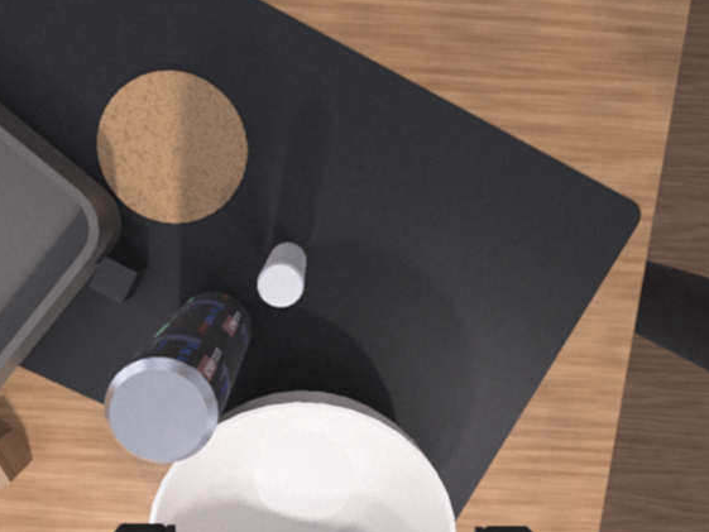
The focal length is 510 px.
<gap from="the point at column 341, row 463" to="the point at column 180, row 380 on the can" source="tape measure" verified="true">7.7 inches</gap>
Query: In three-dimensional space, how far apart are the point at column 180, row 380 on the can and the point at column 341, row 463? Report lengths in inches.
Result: 7.7 inches
